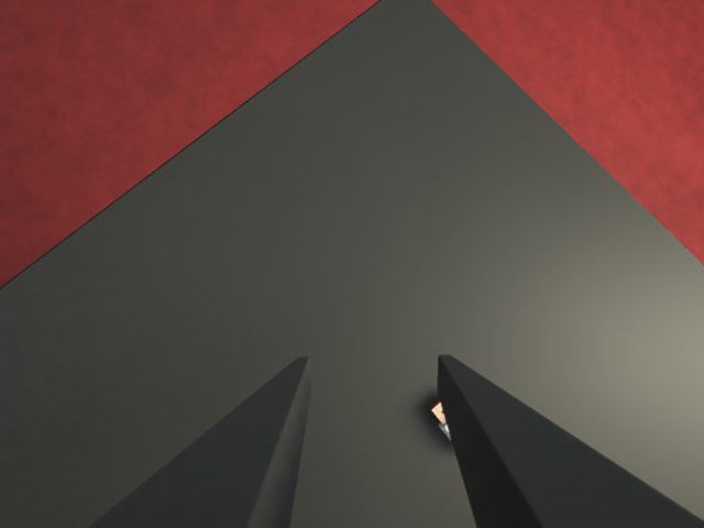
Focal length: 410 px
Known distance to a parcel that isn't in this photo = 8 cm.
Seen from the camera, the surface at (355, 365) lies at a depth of 20.3 cm.
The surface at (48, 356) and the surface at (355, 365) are 14 cm apart.
